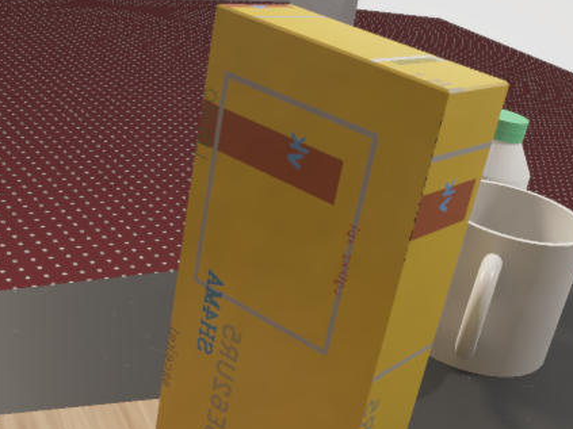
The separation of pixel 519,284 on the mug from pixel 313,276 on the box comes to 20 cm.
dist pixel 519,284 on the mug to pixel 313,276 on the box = 20 cm.
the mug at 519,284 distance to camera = 43.3 cm.
